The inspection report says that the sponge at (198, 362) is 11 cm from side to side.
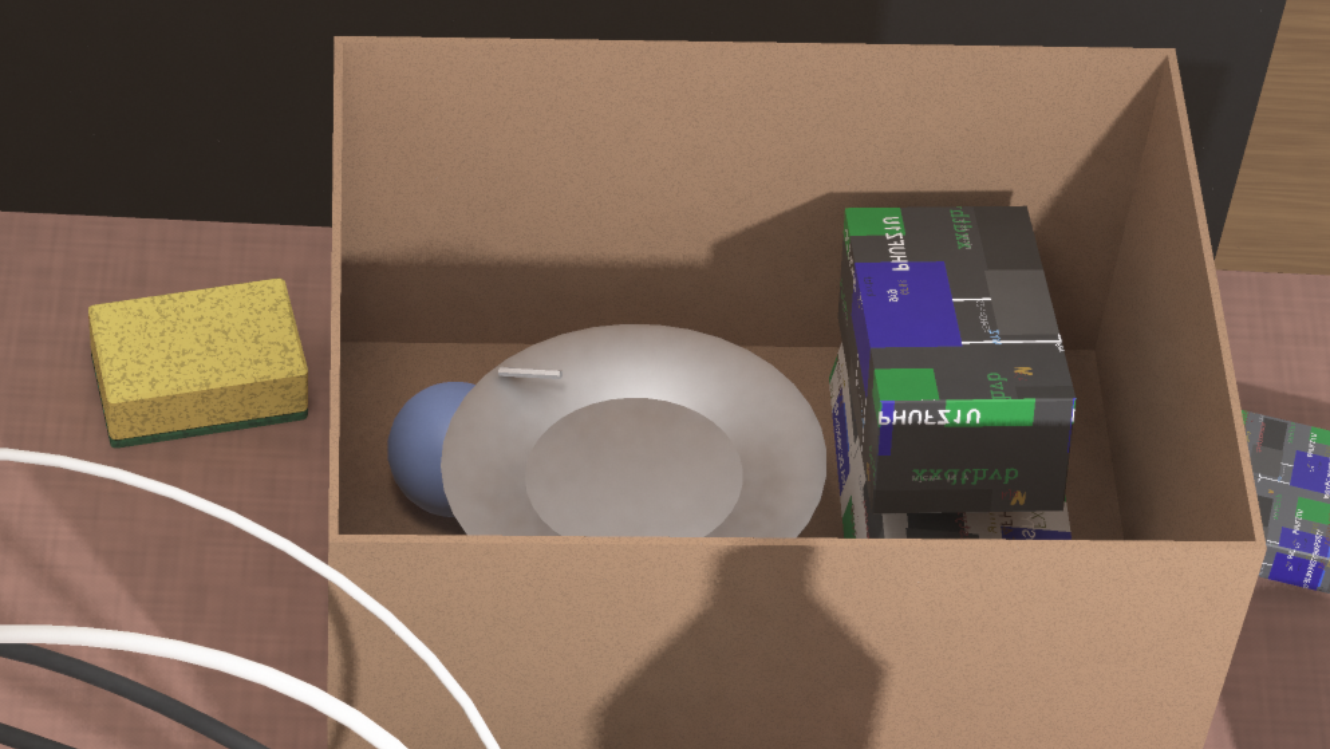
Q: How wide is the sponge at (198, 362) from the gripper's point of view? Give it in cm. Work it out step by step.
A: Physical span ≈ 11.0 cm (as stated)
No estimate is needed, so the answer is 11.0 cm.
